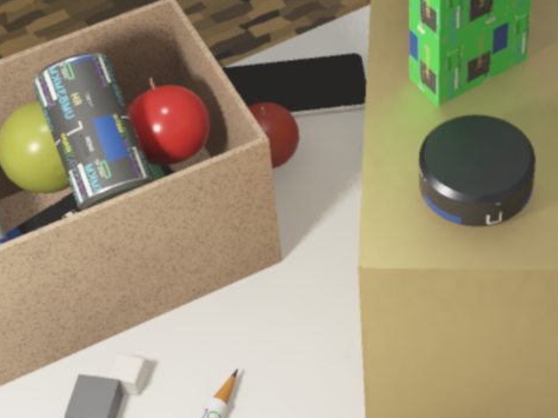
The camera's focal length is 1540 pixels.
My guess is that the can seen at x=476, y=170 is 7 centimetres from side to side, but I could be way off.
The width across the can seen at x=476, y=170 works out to 8 centimetres.
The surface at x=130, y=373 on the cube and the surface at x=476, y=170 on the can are 39 centimetres apart.
